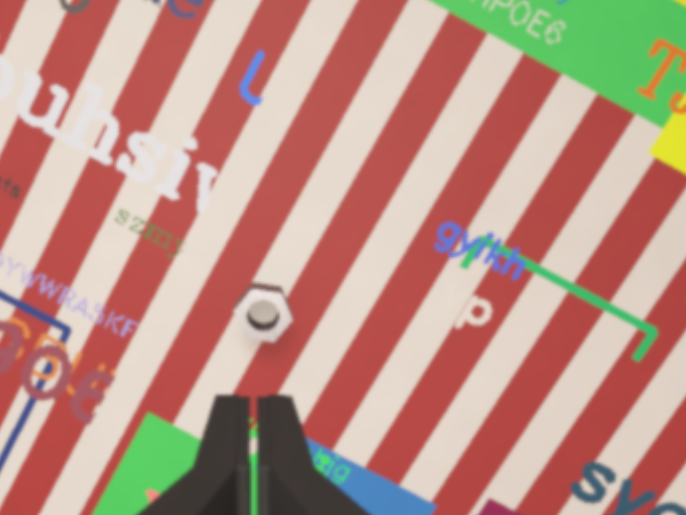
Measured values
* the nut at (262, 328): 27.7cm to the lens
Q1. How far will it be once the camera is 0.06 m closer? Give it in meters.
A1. 0.217 m

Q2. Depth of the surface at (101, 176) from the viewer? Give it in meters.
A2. 0.265 m

